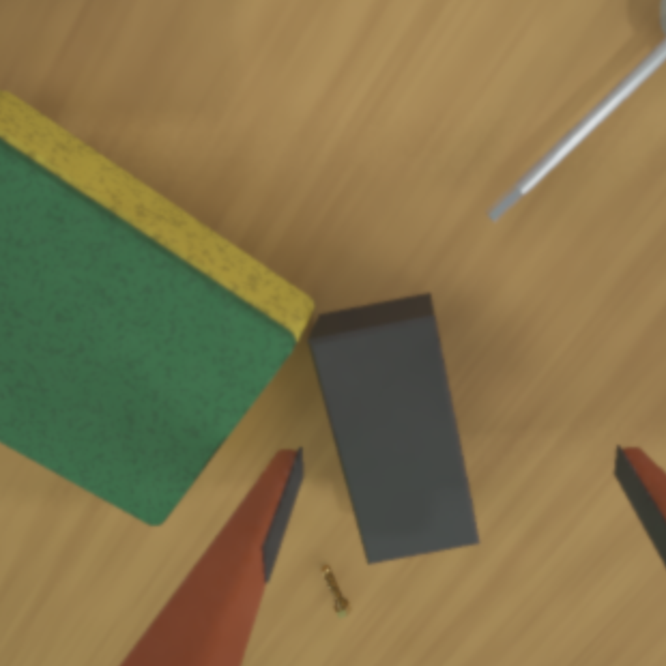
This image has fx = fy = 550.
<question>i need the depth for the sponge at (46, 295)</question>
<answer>5 inches</answer>
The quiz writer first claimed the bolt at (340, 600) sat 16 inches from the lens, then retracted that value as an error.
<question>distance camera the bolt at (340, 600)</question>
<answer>7.3 inches</answer>
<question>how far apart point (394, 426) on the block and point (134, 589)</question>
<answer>4.3 inches</answer>
